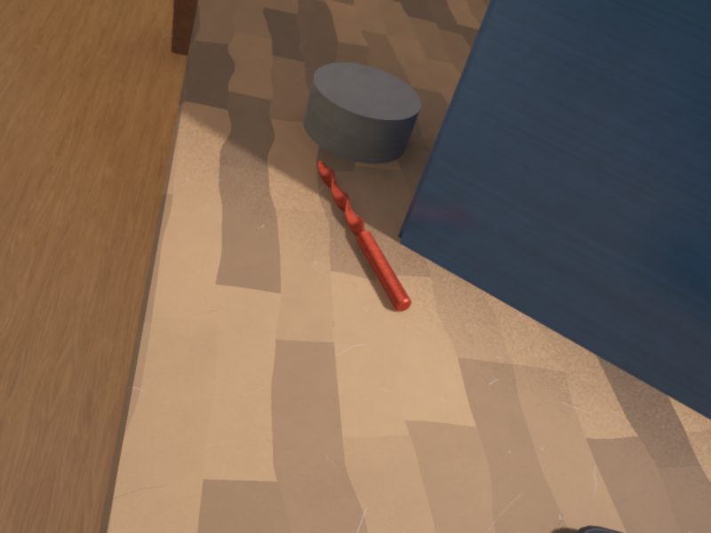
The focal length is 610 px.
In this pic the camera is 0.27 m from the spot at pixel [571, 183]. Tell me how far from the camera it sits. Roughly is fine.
0.27 m
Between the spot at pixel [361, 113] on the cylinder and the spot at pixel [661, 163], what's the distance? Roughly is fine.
0.17 m
